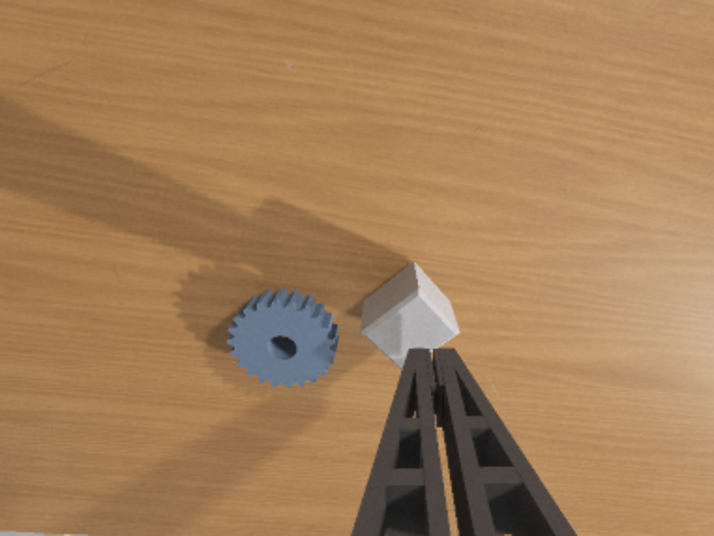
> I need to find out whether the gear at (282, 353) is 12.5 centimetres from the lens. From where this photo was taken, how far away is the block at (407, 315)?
Approximately 10.6 centimetres.
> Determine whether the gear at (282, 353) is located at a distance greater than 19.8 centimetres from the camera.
no
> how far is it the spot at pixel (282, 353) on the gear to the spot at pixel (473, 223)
Roughly 8.6 centimetres in a straight line.
